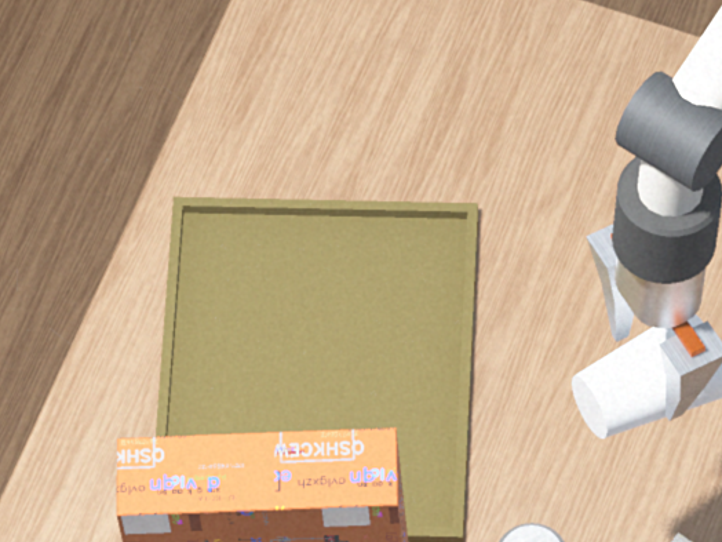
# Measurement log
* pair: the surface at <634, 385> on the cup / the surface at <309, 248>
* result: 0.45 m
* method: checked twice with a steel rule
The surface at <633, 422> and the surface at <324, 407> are 0.37 m apart.
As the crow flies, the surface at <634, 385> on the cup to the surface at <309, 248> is 0.45 m.
